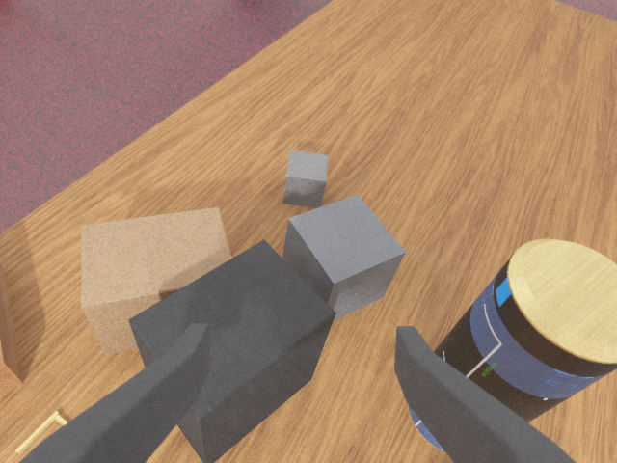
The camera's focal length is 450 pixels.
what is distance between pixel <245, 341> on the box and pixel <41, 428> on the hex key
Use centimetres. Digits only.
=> 13
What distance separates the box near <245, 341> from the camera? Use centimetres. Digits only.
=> 19
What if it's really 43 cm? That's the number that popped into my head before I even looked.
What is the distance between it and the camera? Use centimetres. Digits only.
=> 19
